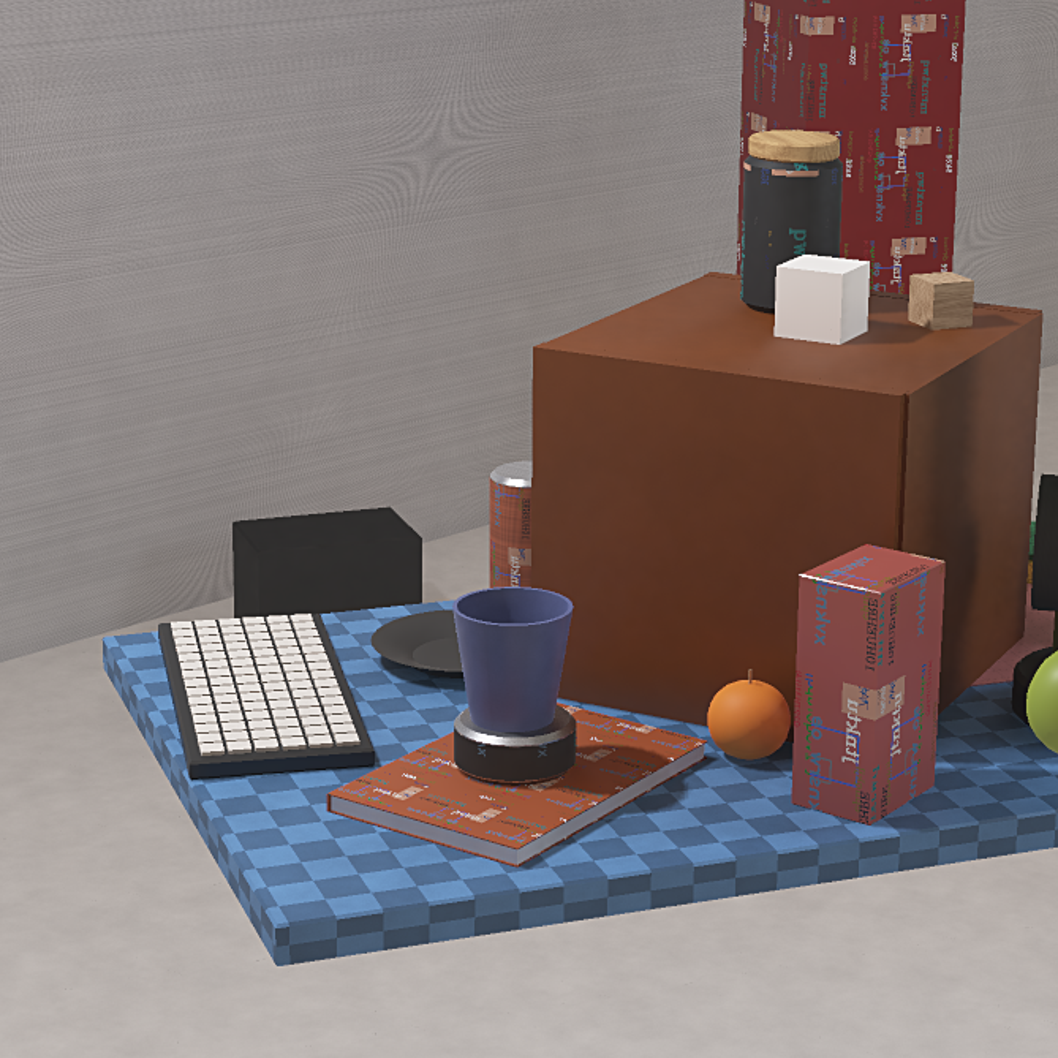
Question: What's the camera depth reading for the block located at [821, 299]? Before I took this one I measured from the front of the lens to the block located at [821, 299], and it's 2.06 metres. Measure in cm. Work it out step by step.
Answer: Distance ~ 206.0 cm (given)
Answer: 206.0 cm
